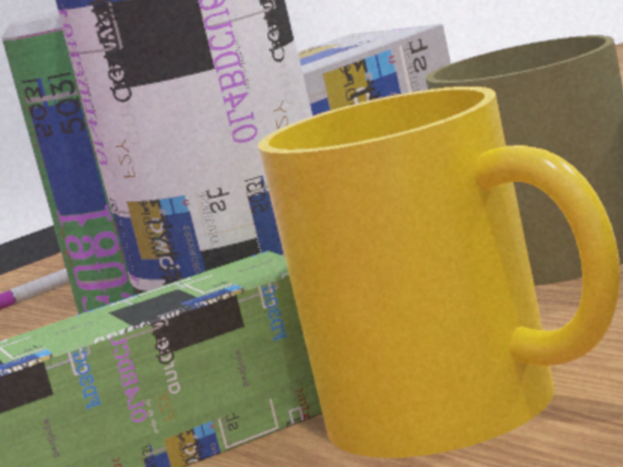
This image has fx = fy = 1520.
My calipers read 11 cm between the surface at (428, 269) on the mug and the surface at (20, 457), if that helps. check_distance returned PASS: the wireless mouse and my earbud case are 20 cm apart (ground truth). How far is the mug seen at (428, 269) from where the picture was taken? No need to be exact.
35 cm.

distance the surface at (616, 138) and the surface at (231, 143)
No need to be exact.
13 cm.

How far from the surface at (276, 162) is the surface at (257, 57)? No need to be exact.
7 cm.

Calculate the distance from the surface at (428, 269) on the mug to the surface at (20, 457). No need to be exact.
11 cm.

